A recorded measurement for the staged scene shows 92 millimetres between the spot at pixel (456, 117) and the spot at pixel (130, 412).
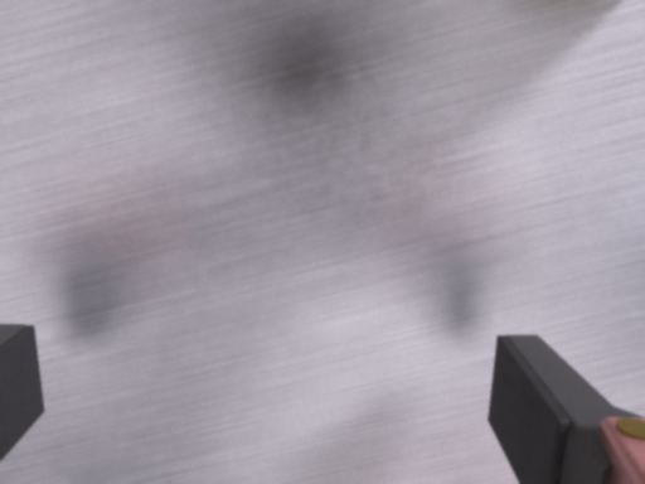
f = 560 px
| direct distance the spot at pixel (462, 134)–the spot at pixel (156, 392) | 83 millimetres. |
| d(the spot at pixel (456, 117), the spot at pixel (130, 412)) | 92 millimetres. |
